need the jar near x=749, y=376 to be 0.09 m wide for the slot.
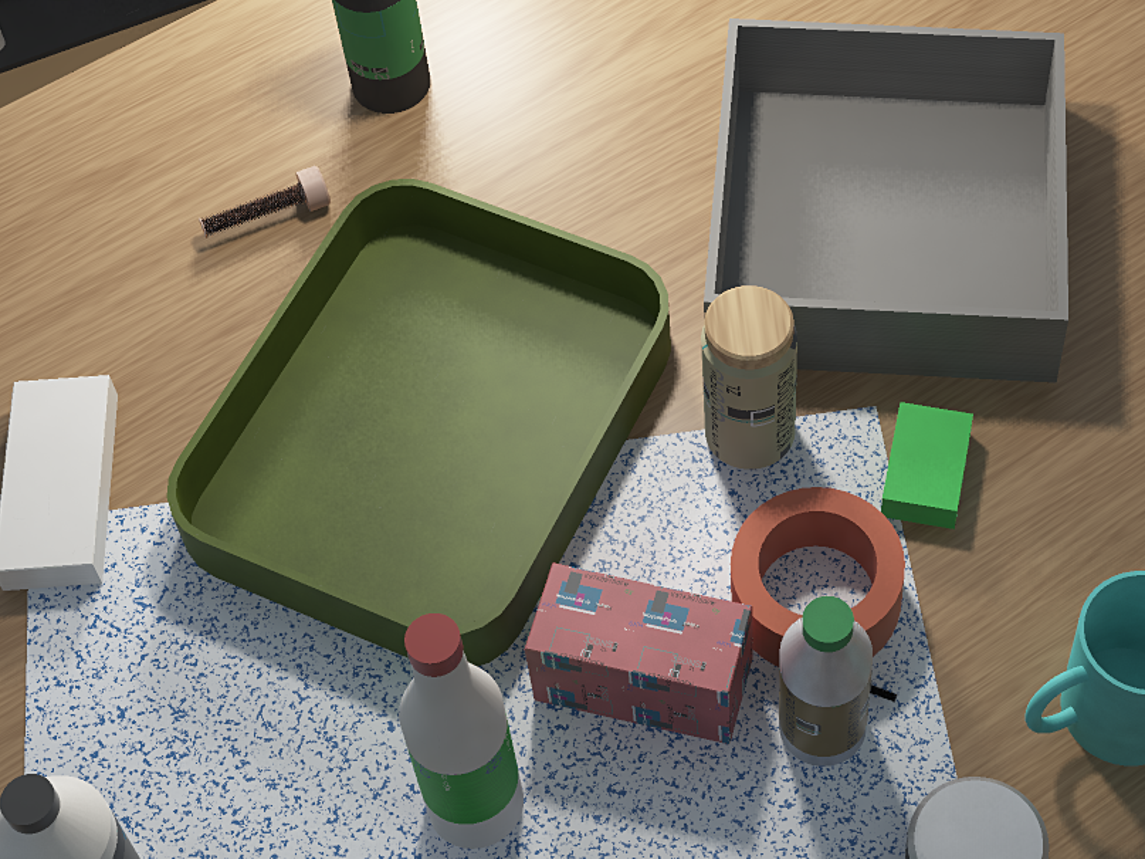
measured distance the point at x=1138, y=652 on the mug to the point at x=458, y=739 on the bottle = 0.46 m
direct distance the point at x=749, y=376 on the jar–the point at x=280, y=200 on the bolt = 0.42 m
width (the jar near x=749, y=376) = 0.06 m
